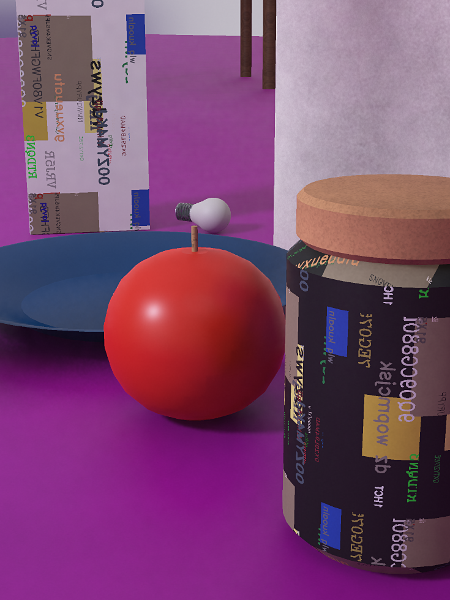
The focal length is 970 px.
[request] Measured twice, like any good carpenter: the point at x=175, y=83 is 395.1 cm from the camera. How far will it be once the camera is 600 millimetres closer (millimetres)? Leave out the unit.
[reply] 3351
